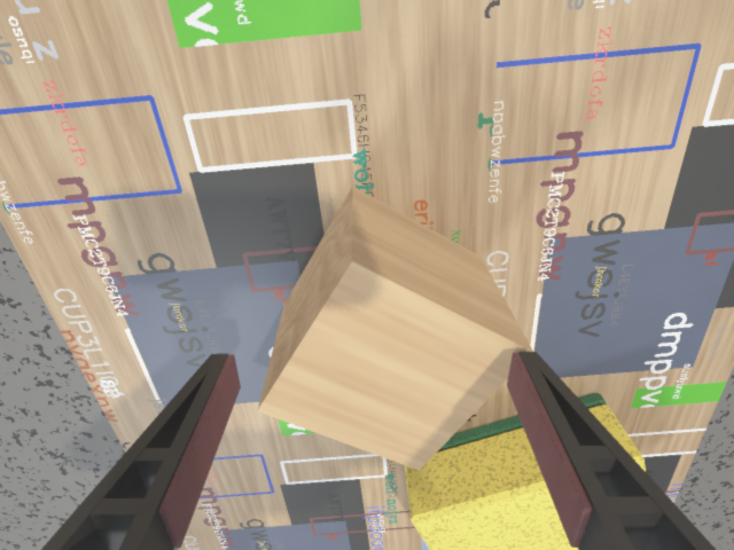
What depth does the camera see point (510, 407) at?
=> 7.7 inches
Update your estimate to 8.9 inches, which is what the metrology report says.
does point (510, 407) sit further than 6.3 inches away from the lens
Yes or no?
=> yes
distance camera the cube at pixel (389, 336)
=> 4.9 inches
